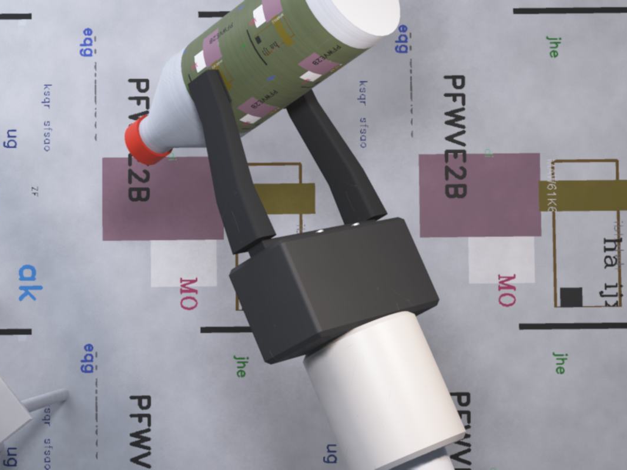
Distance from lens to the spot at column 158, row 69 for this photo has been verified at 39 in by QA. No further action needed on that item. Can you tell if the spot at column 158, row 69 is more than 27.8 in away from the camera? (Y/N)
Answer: Y
